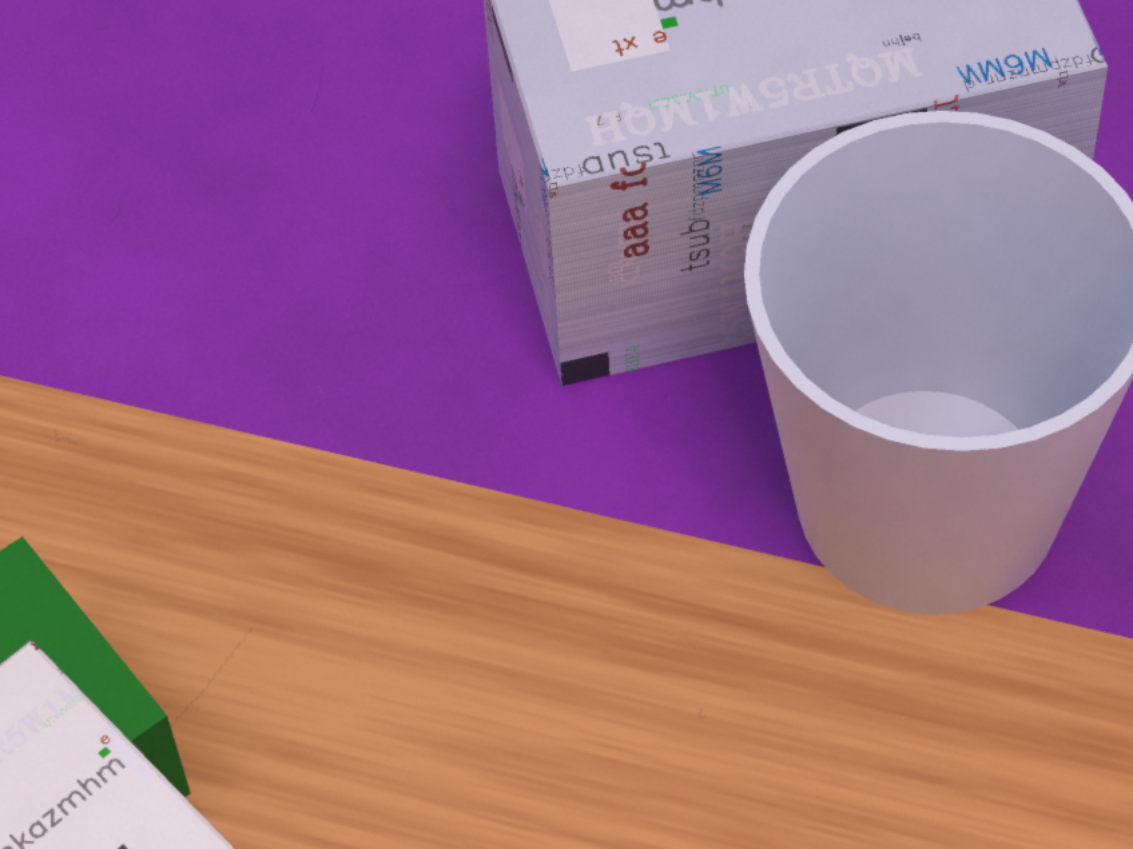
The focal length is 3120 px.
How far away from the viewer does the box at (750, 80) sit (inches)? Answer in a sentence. The z-distance from the camera to the box at (750, 80) is 26.5 inches.
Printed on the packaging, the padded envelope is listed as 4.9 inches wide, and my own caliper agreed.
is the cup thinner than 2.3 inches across No.
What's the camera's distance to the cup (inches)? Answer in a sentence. The cup sits 27.4 inches from the camera.
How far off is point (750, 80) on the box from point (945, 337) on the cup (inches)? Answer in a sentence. Measured in 3D, the distance from point (945, 337) on the cup to point (750, 80) on the box is 3 inches.
